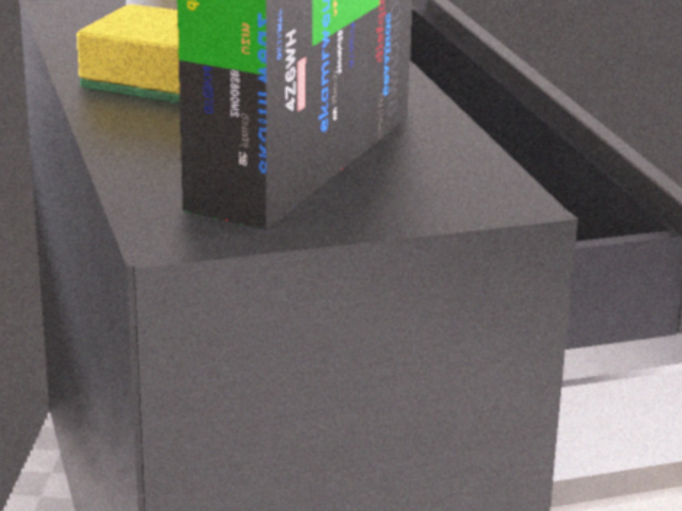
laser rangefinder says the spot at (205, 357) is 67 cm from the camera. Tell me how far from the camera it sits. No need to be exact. 67 cm
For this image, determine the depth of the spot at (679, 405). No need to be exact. 78 cm
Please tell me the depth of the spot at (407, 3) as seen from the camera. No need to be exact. 77 cm
